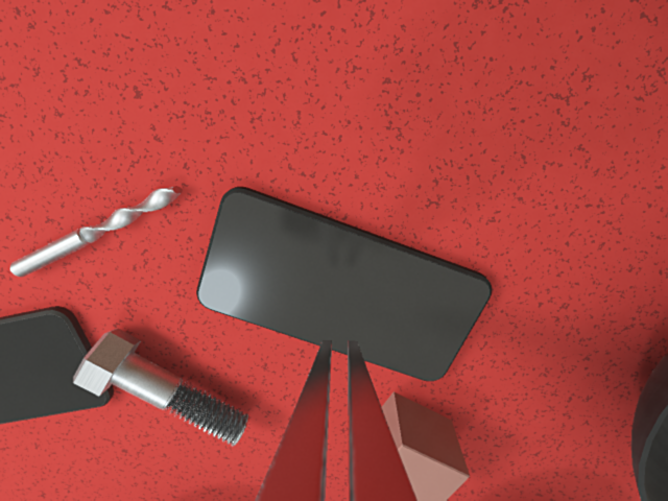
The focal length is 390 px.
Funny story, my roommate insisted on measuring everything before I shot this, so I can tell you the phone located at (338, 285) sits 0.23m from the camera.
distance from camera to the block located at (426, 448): 0.233m
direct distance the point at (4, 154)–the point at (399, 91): 0.22m
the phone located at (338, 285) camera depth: 0.23m
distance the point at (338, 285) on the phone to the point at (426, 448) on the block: 0.111m
